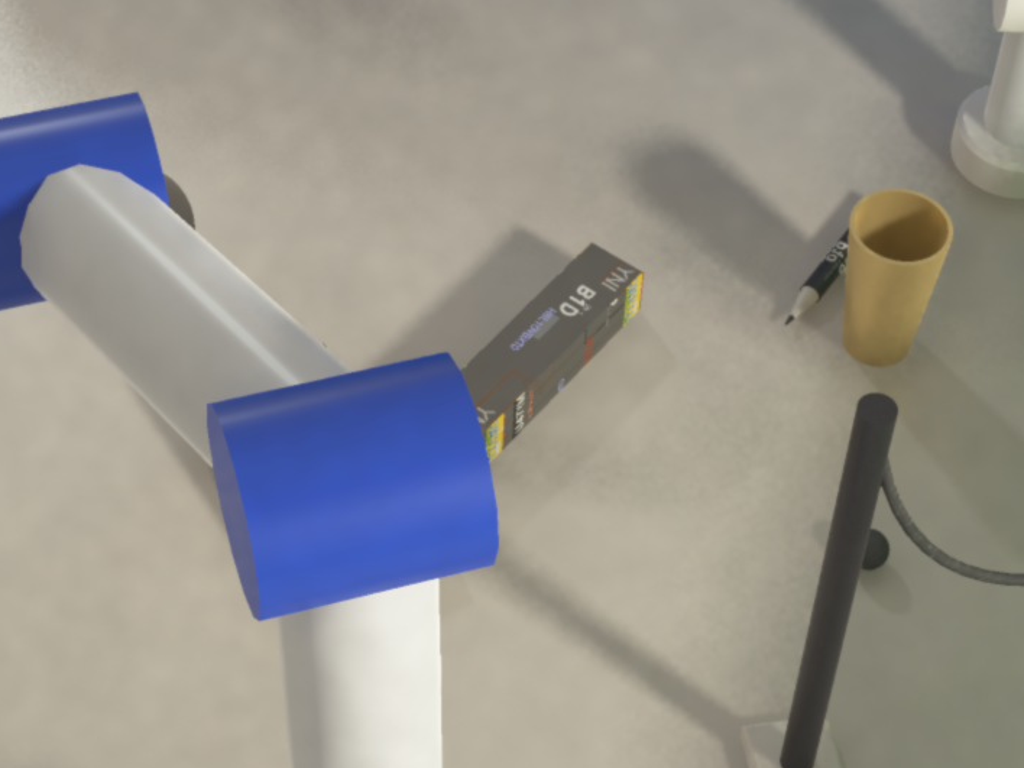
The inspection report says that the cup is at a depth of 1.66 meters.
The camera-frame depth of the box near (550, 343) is 1.7 meters.
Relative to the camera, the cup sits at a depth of 1.66 meters.
